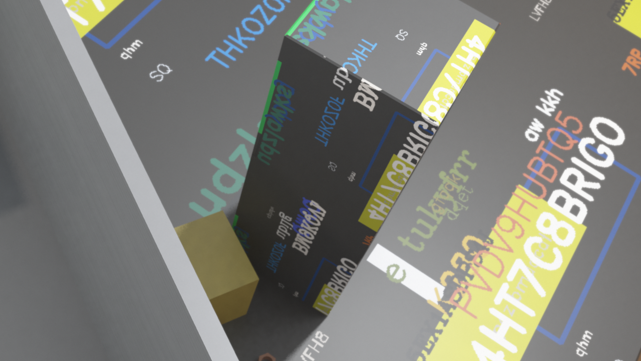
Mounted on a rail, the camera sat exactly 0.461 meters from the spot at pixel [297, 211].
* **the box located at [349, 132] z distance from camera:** 0.39 meters.
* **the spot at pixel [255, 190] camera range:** 0.467 meters.
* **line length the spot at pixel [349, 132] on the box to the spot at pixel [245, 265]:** 0.127 meters.
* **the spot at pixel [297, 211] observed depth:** 0.461 meters.
